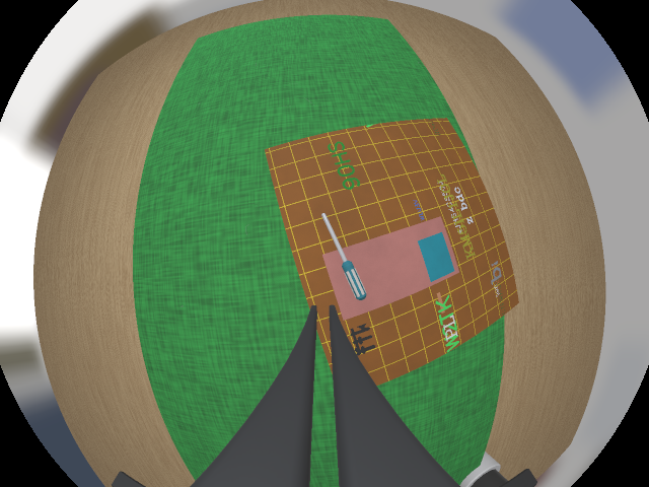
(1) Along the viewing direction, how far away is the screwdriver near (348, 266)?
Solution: Estimated at 21.2 centimetres.
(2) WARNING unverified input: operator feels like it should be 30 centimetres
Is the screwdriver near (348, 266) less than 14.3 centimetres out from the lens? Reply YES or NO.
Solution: NO
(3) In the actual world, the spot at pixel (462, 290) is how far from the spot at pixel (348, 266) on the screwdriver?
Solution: I get 15 centimetres.
